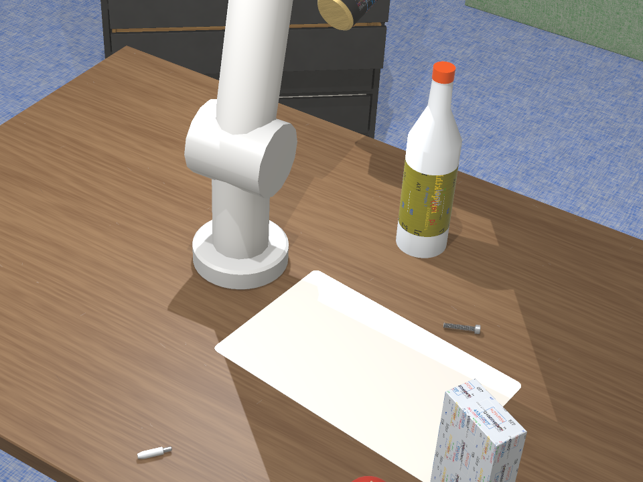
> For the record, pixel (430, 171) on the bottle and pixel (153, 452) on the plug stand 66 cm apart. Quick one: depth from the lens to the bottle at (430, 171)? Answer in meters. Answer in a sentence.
The camera is 1.96 m from the bottle at (430, 171).
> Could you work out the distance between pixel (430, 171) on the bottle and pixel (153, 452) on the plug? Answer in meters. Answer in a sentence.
That's given as 0.66 m.
